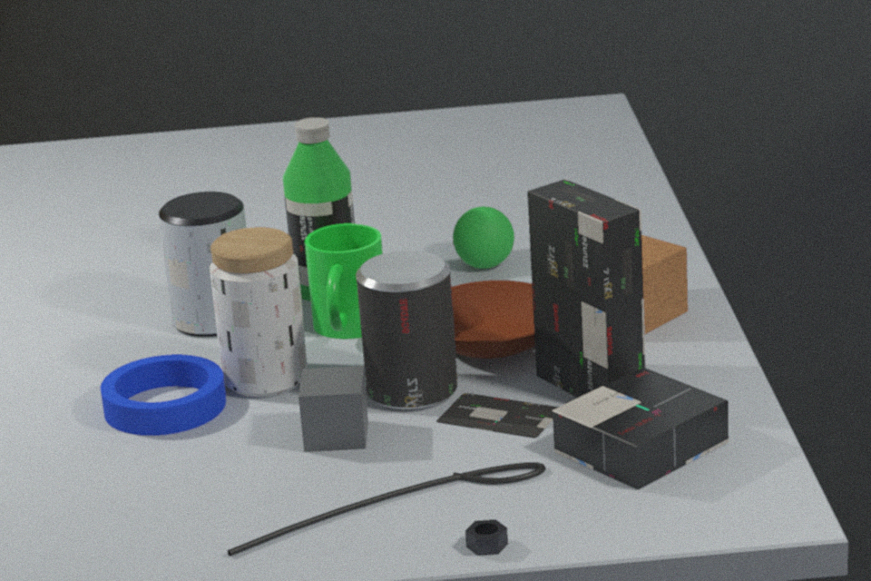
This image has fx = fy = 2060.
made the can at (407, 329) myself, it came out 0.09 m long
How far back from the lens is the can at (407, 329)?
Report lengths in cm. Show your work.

Real size = 9.0 cm (given)
Edges: (401, 251), (413, 410)
Size in the image = √((413 − 401)² + (410 − 251)²) = 159 px
Distance from the camera = focal length × real size ÷ size in the image = 2060 × 9.0 ÷ 159 = 116.6 cm
